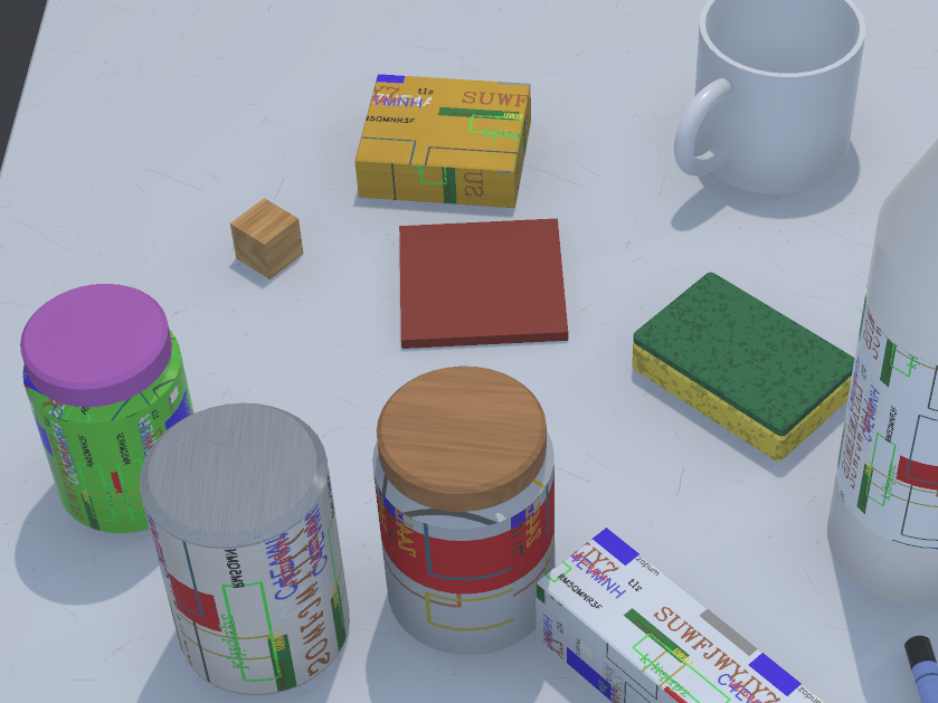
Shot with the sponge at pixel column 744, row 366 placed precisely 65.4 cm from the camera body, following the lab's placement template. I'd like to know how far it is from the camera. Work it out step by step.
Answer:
Distance from the camera ≈ 65.4 cm, as given
There's nothing to calculate: the depth is 65.4 cm.
